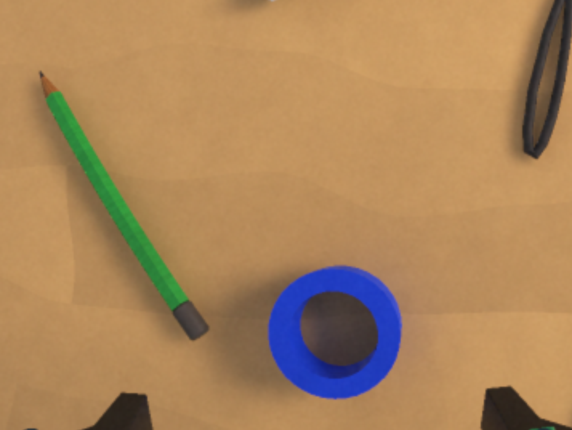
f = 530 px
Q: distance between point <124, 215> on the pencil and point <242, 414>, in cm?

Approx. 10 cm.

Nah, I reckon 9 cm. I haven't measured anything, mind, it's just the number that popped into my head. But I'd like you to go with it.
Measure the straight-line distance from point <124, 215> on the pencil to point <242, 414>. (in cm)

Approx. 10 cm.

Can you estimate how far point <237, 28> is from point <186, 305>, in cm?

Approx. 12 cm.

